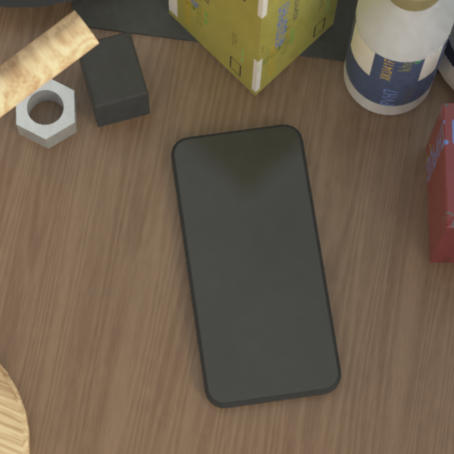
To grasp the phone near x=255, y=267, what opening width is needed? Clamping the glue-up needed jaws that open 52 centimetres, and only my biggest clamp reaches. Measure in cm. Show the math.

Distance from the camera: about 98.8 cm
Endpoints: (188, 275), (322, 256)
Span in the image = sqrt((322 - 188)^2 + (275 - 256)^2) = 135 px
Focal length: about 1820 px
Physical span = distance from the camera * span in the image / focal length = 98.8 * 135 / 1820 = 7.3 cm
